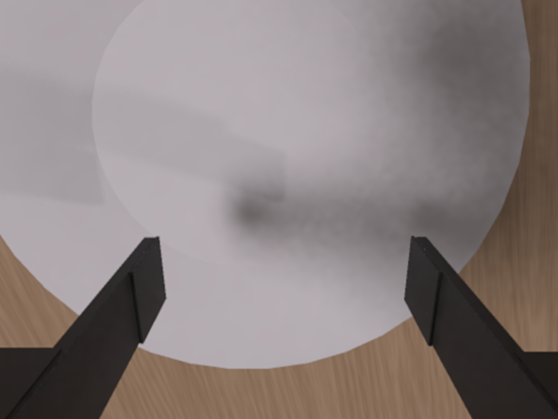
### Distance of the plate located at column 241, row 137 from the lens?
15.2 cm

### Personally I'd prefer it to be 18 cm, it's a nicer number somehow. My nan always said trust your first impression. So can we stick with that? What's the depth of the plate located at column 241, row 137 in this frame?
15.2 cm

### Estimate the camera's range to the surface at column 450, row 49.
13.1 cm

